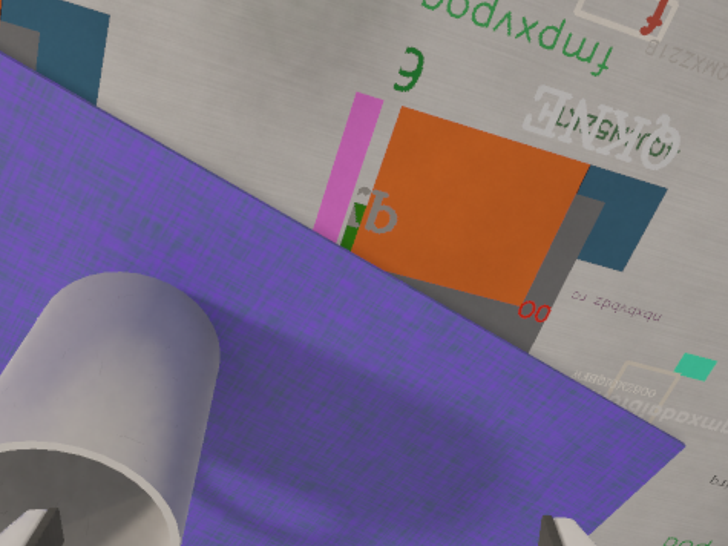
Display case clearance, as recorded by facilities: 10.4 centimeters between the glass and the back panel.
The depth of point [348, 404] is 34.5 centimeters.
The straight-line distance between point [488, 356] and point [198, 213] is 14.7 centimeters.
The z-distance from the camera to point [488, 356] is 33.6 centimeters.
